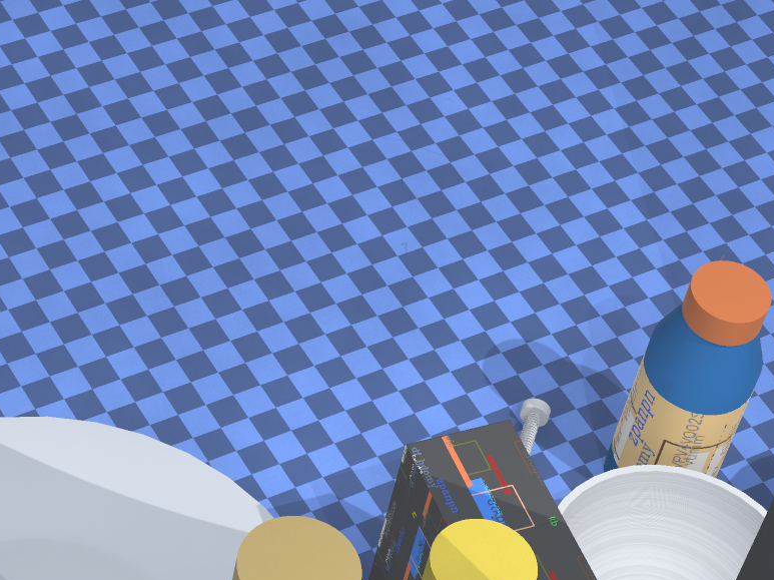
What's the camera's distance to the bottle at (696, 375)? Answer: ~96.9cm
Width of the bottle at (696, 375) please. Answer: ~4.2cm
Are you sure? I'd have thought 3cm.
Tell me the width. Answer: ~4.2cm
